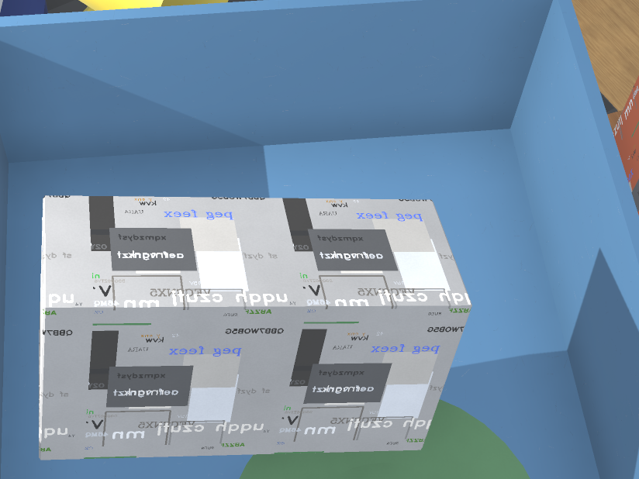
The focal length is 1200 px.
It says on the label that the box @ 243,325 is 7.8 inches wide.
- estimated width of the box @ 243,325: 7.8 inches.
